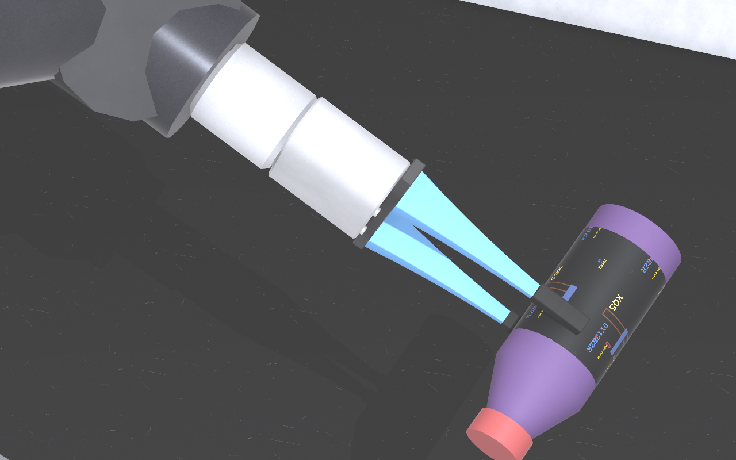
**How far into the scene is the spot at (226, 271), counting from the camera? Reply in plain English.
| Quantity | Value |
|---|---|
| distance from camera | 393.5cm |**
Seen from the camera, the spot at (226, 271) lies at a depth of 393.5cm.

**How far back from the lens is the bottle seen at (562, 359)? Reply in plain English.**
The distance between the lens and the bottle seen at (562, 359) is 130.8cm.

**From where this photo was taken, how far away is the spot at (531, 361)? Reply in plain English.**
The range from the camera to the spot at (531, 361) is 130.8cm.

